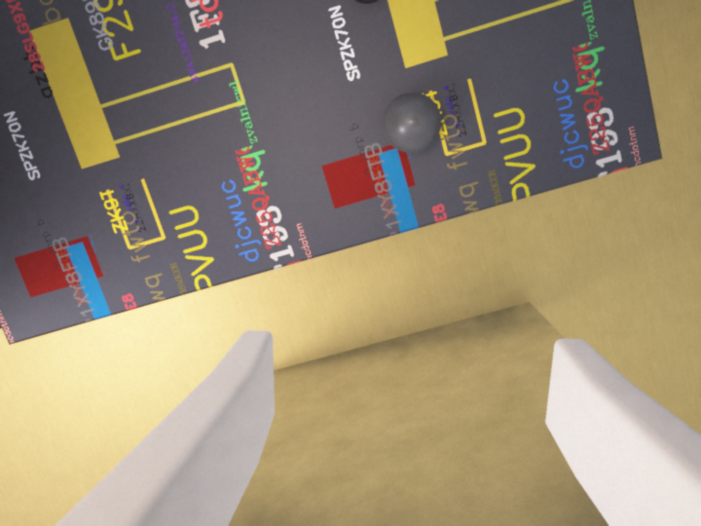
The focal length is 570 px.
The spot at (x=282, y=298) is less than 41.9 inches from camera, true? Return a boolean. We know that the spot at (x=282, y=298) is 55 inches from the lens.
False
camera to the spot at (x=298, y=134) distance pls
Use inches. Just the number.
20.8
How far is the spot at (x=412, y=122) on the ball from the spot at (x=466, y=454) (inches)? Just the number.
22
